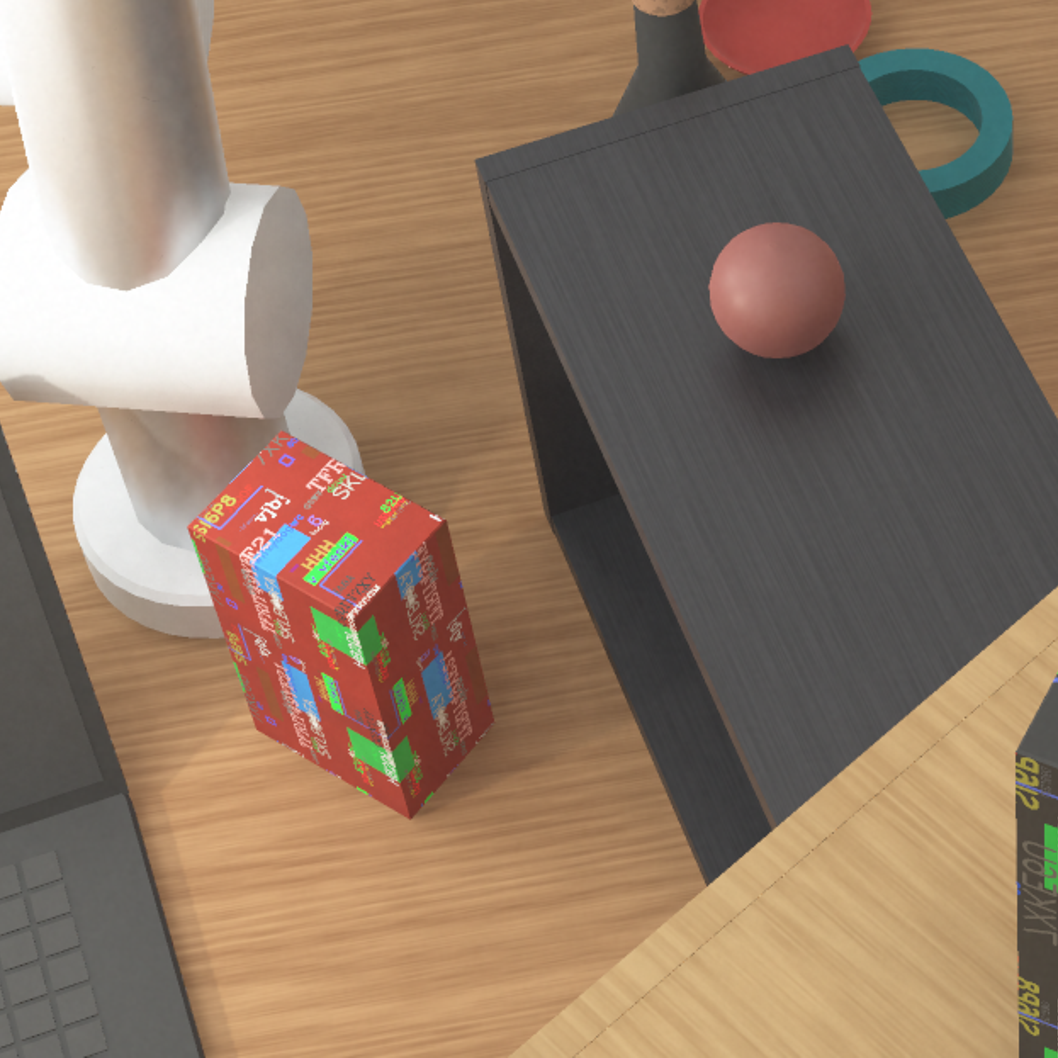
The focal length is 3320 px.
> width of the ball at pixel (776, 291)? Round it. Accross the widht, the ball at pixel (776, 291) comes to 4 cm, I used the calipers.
4 cm
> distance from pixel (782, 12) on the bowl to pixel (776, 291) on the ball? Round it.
around 41 cm
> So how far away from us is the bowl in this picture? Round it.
around 137 cm
